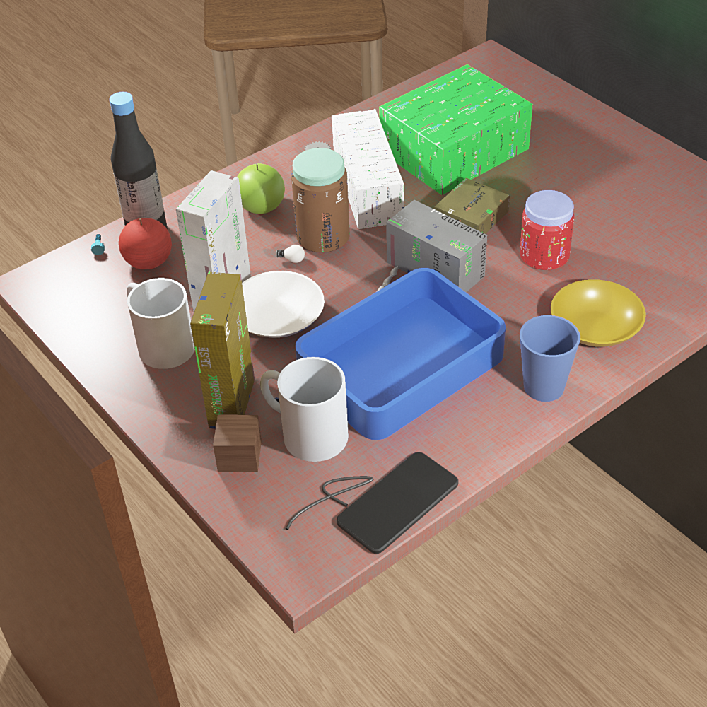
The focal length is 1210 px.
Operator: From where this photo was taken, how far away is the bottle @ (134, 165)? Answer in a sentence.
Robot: Its depth is about 1.65 metres.
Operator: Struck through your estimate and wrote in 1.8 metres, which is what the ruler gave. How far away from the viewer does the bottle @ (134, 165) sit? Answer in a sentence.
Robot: No need to estimate: it's 1.8 metres.
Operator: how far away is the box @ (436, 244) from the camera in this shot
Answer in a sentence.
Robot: The camera is 1.76 metres from the box @ (436, 244).
